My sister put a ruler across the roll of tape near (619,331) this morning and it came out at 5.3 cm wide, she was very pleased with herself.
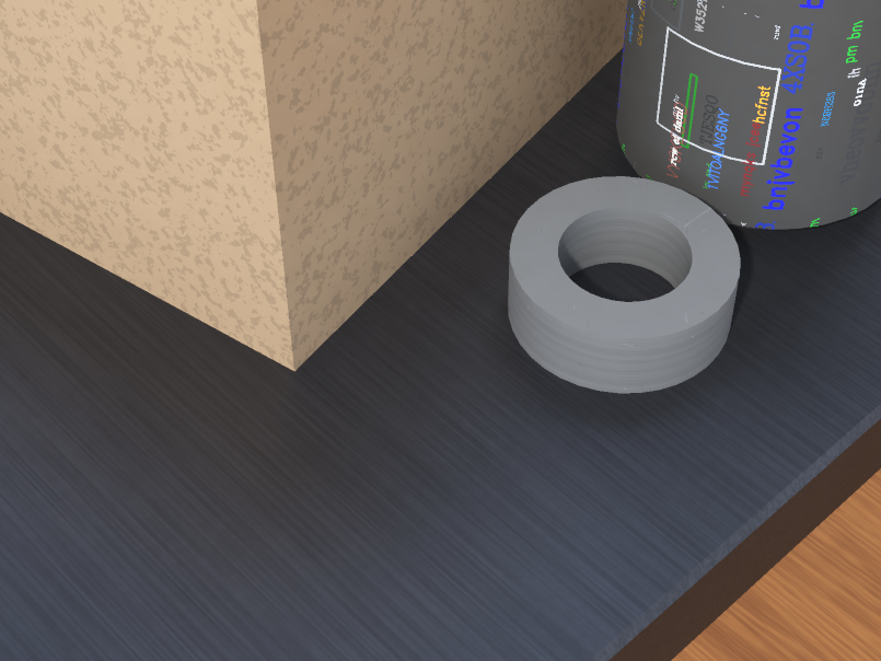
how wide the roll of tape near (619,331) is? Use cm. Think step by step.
Actual size = 5.3 cm, as given
No estimate is needed, so the answer is 5.3 cm.
